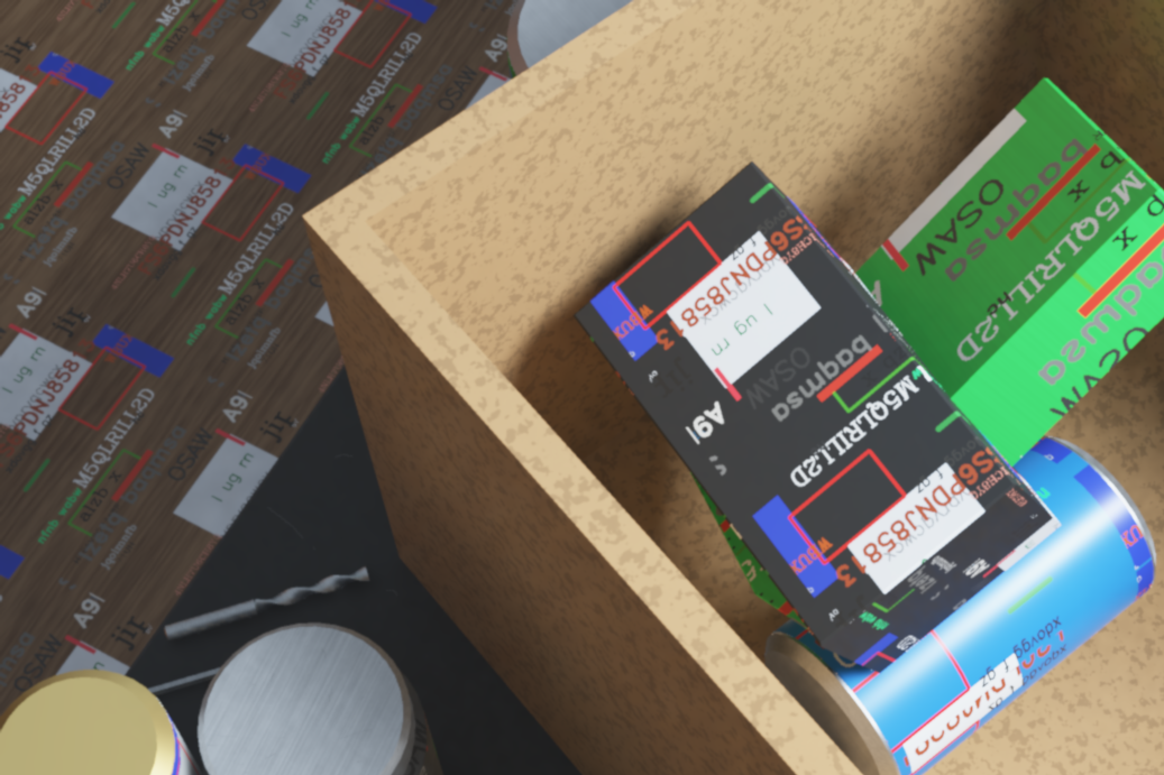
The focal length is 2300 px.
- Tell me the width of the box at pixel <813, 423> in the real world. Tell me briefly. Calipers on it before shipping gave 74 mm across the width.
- The width of the box at pixel <813, 423> is 74 mm.
